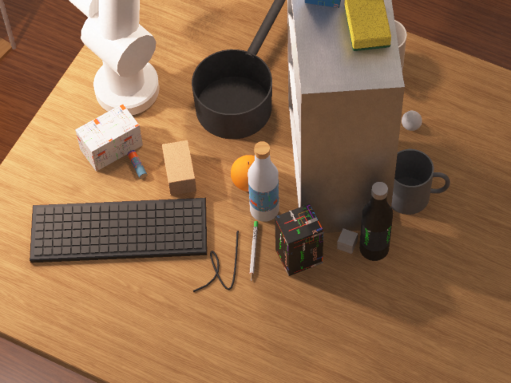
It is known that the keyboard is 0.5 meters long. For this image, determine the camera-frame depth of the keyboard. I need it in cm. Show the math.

Real size ≈ 50.0 cm (your figure)
Edge pixels: (31, 234), (206, 226)
Size in pixels = sqrt((206 - 31)^2 + (234 - 226)^2) = 175 px
Focal length ≈ 1420 px
Depth = focal length * real size / size in pixels = 1420 * 50.0 / 175 = 405.7 cm
